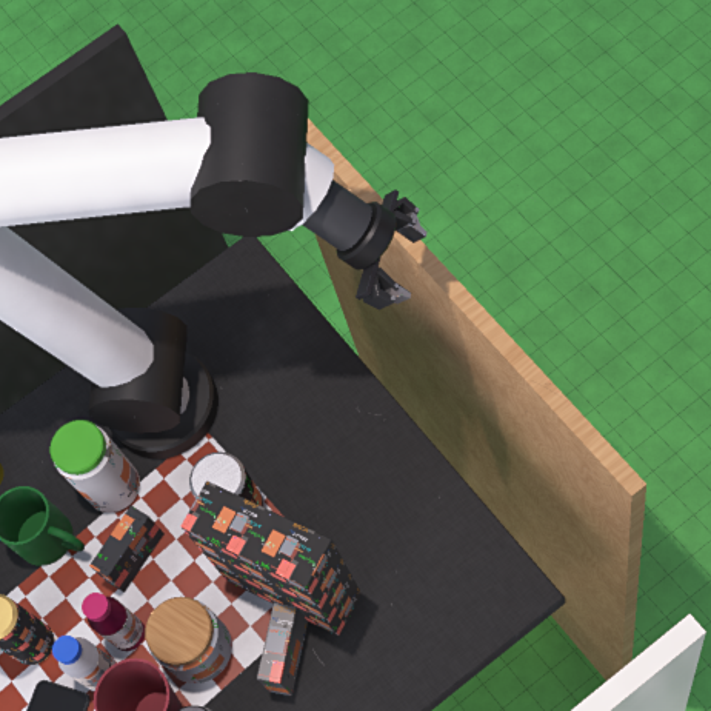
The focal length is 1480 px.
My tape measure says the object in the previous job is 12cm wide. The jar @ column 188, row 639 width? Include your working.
Depth ≈ 165.6 cm
Edges: (162, 665), (213, 614)
Apparent size = √((213 - 162)² + (665 - 614)²) = 72 px
True size = depth × apparent size / focal length = 165.6 × 72 / 1480 = 8.1 cm
